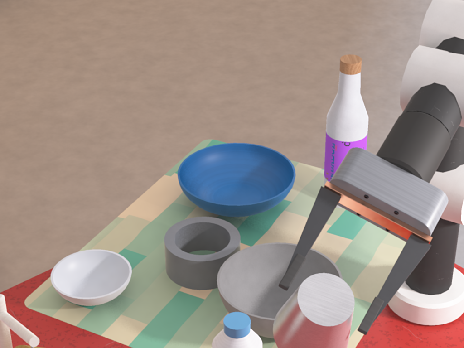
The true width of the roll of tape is 9.4 cm.
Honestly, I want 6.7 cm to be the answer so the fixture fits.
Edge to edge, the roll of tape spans 9.4 cm.
